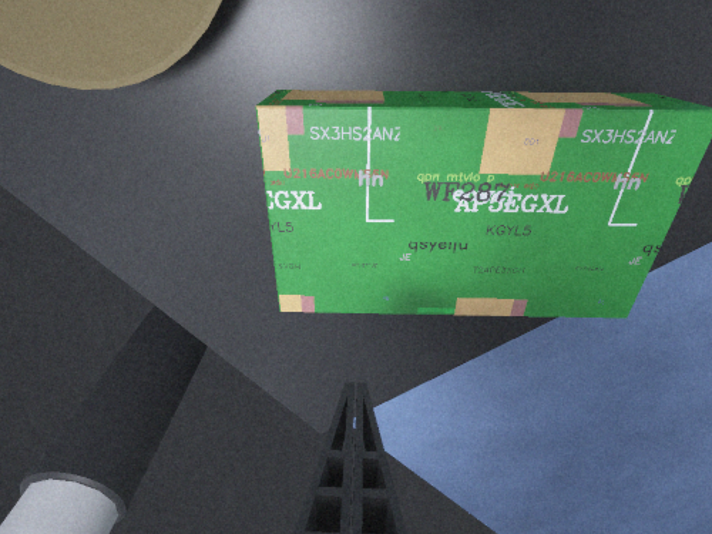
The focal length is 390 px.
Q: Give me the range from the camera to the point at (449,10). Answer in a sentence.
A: Relative to the camera, the point at (449,10) sits at a depth of 0.166 m.
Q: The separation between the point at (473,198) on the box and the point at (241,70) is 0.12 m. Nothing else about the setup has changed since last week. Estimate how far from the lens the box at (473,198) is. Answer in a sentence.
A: The box at (473,198) is at a depth of 0.165 m.
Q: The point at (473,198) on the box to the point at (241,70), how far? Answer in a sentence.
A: The distance from the point at (473,198) on the box to the point at (241,70) is 0.12 m.
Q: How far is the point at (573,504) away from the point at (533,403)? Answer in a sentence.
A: The segment joining the point at (573,504) and the point at (533,403) has a length of 0.156 m.
